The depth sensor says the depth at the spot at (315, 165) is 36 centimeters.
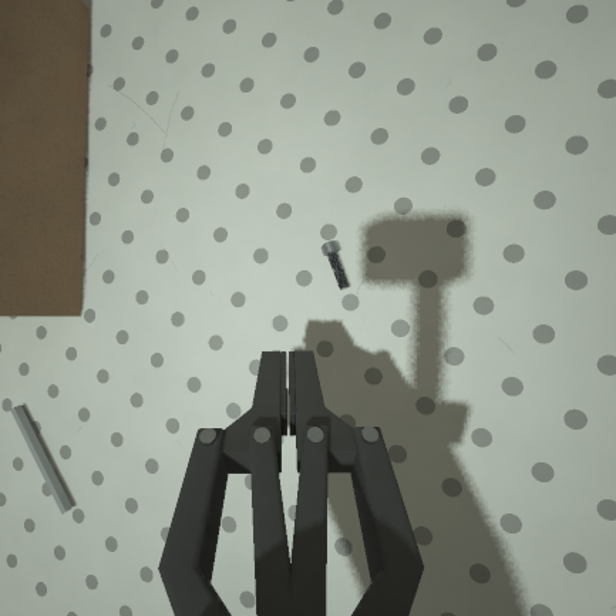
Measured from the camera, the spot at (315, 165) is 36 centimeters away.
